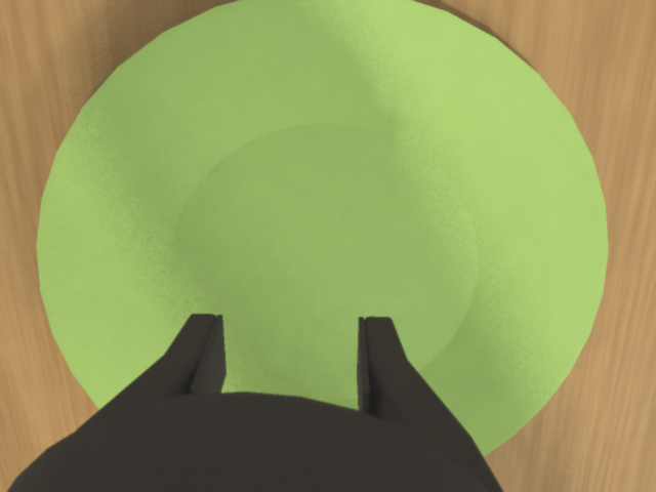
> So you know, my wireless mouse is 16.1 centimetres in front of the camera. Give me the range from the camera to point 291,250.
About 28 centimetres
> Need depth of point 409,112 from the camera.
About 25.2 centimetres
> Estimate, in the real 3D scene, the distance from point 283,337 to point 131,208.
About 9.4 centimetres
